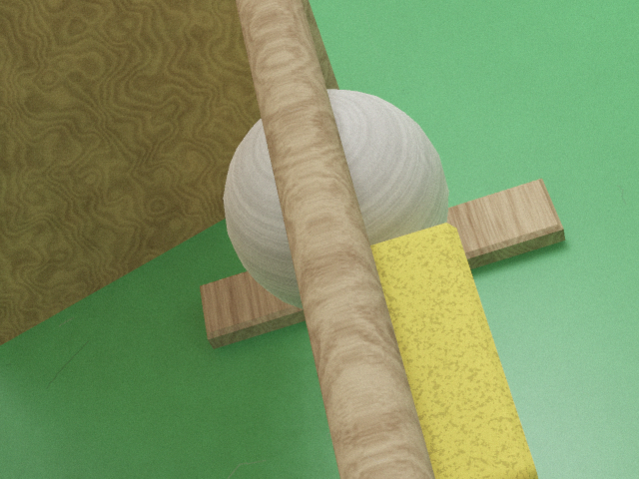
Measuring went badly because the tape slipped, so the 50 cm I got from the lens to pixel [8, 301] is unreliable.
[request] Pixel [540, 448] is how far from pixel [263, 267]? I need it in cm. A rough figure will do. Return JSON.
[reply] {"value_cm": 17}
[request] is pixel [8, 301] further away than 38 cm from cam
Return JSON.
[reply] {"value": true}
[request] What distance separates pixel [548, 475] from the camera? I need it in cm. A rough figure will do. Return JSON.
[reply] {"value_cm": 43}
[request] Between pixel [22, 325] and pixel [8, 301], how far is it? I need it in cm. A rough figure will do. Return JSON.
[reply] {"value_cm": 2}
